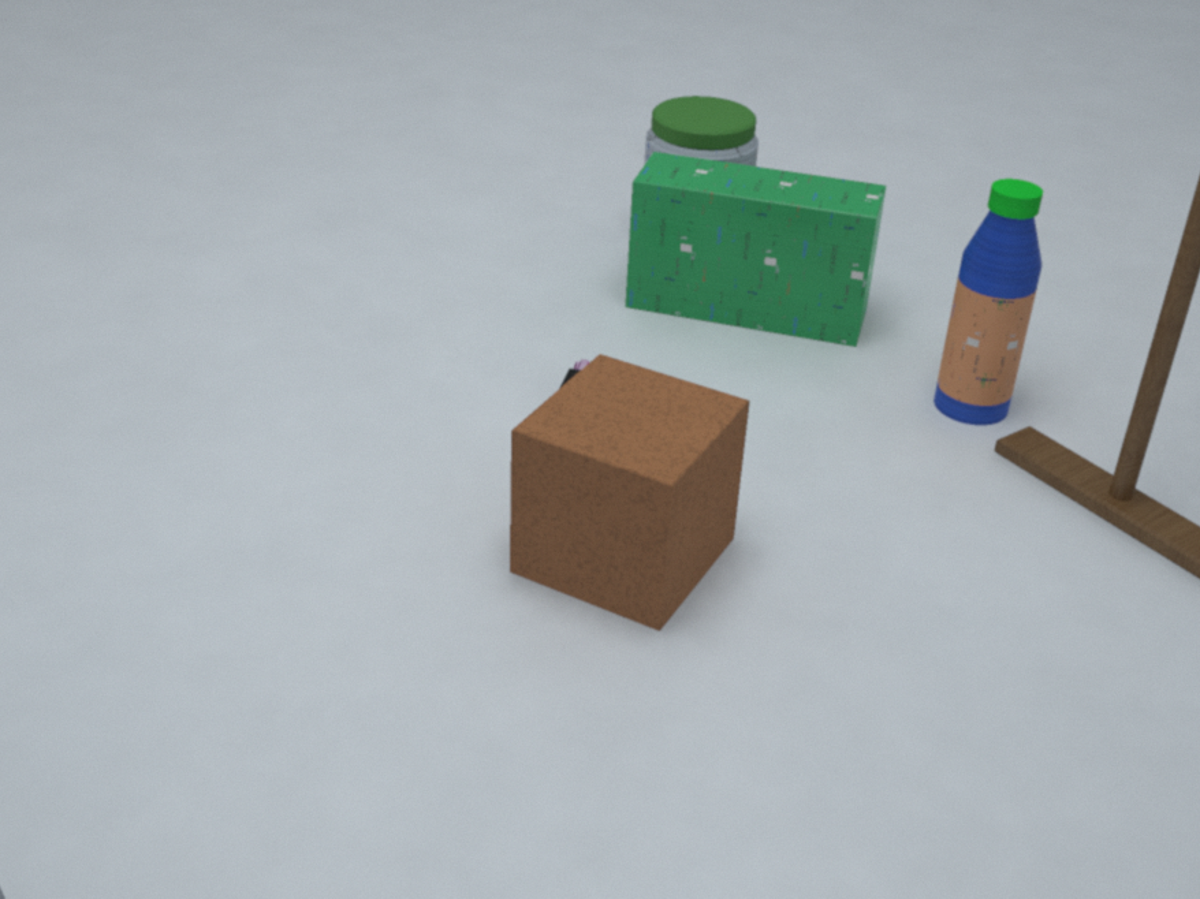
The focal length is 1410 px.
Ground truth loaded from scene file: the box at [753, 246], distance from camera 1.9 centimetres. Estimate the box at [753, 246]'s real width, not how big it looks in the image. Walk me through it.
1.9 centimetres can't be right, so I'll go by the picture.
Distance ~ 98.4 cm
Edges: (736, 326), (762, 168)
Size in the image = sqrt((762 - 736)**2 + (326 - 168)**2) = 160 px
True size = distance * size in the image / focal length = 98.4 * 160 / 1410 = 11.2 cm
